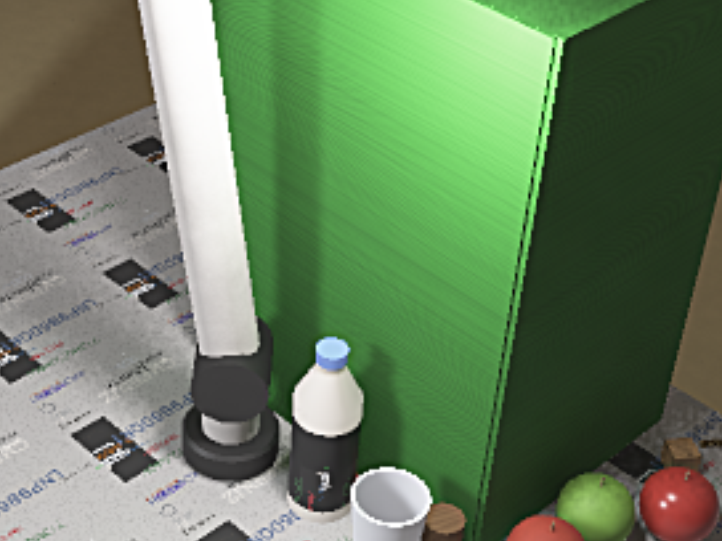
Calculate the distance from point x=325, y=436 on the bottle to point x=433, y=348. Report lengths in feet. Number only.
0.4
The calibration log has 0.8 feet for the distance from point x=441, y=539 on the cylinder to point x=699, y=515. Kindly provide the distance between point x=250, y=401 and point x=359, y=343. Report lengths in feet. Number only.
0.4
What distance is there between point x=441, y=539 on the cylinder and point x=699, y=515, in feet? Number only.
0.8
